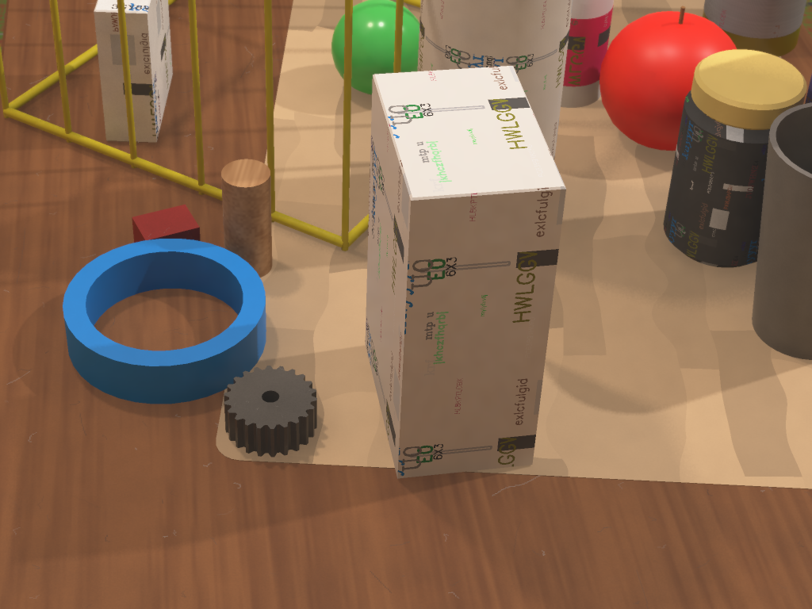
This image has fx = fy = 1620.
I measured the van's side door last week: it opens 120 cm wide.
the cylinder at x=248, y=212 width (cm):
2.4
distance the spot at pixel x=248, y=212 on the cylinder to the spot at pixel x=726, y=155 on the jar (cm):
24.1
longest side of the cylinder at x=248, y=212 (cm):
5.3
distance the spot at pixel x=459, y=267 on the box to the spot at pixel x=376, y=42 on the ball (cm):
31.5
